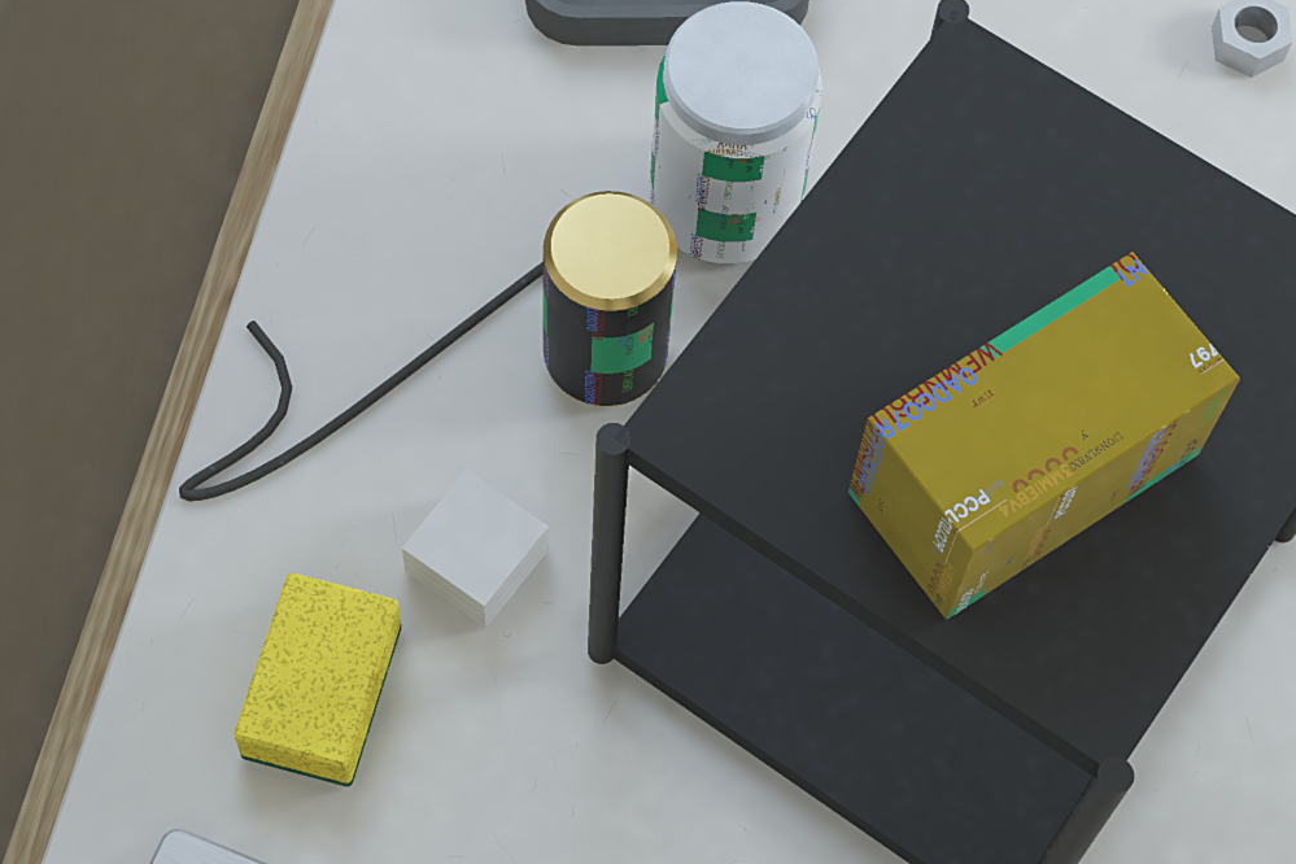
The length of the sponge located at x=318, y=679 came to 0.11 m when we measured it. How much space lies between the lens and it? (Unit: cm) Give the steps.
True span ≈ 11.0 cm, as given
Opposite edges: (289, 770), (347, 586)
Span in pixels = sqrt((347 - 289)^2 + (770 - 586)^2) = 193 px
Focal length ≈ 2710 px
Distance = focal length * true span / span in pixels = 2710 * 11.0 / 193 = 154.5 cm
